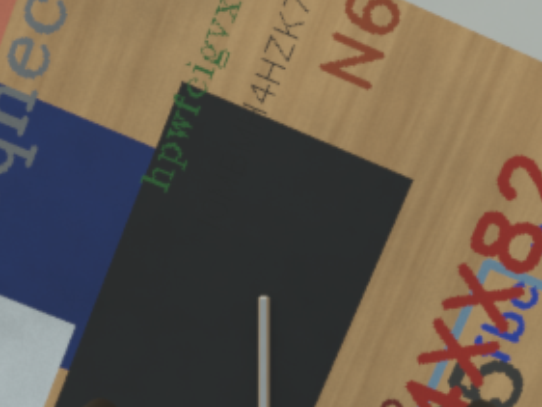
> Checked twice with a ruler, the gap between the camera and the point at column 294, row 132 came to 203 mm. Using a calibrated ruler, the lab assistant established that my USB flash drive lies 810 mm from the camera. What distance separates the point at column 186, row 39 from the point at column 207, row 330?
The Euclidean distance from the point at column 186, row 39 to the point at column 207, row 330 measures 77 mm.
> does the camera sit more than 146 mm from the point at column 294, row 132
Yes.
